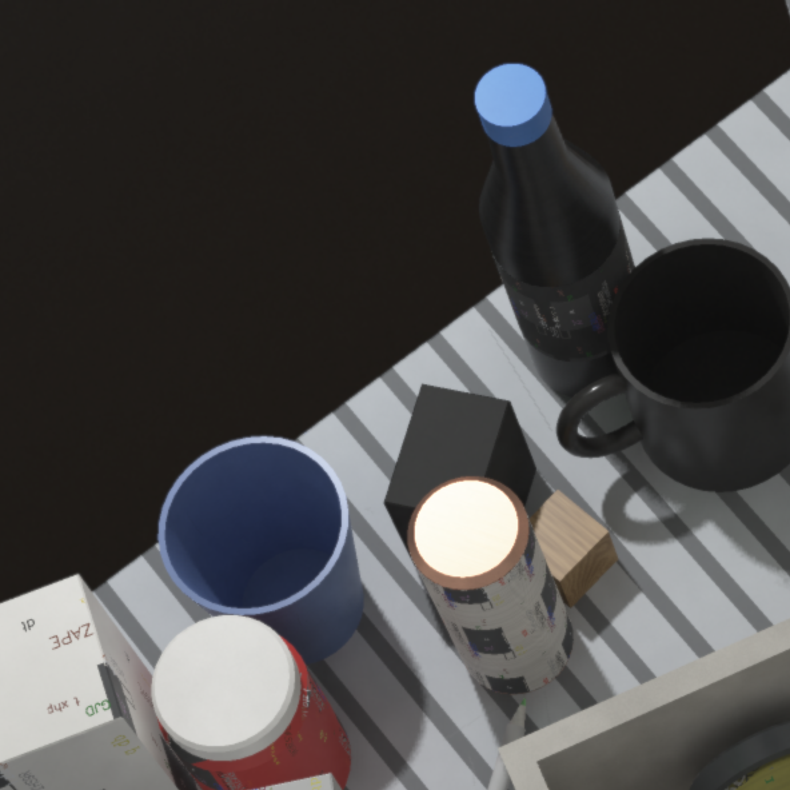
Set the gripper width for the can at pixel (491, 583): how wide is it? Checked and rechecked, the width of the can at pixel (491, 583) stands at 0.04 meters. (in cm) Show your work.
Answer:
Actual span ~ 4.0 cm (given)
There's nothing to calculate: the width is 4.0 cm.
